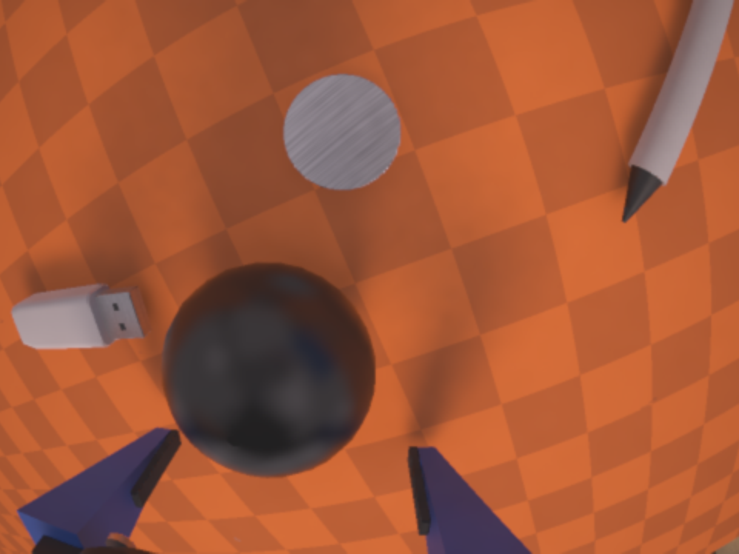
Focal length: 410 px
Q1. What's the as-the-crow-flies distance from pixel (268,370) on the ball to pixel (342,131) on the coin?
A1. 46 mm

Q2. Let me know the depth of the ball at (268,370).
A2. 55 mm

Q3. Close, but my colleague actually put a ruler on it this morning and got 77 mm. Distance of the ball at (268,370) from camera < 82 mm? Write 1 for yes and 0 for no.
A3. 1

